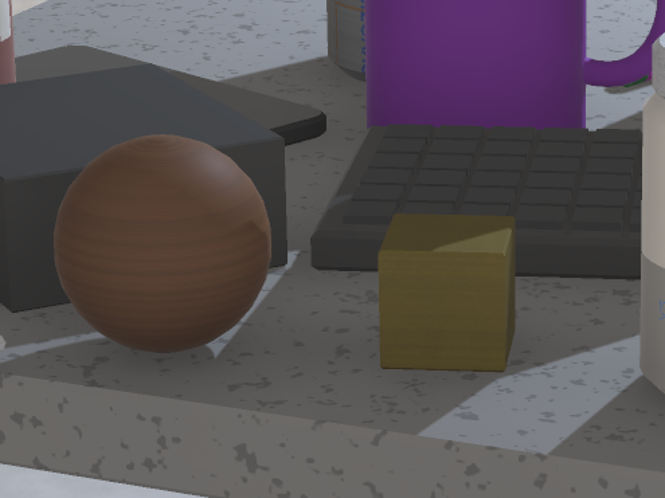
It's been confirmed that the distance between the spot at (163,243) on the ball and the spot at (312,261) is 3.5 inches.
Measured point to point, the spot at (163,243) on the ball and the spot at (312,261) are 3.5 inches apart.
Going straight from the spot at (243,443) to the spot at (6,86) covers 6.8 inches.
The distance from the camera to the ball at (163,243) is 26.9 inches.
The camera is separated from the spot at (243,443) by 26.7 inches.
